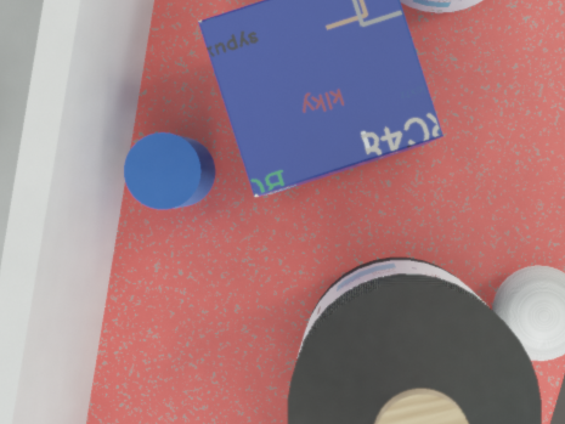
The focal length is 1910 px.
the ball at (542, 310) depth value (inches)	33
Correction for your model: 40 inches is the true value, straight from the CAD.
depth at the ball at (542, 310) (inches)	40
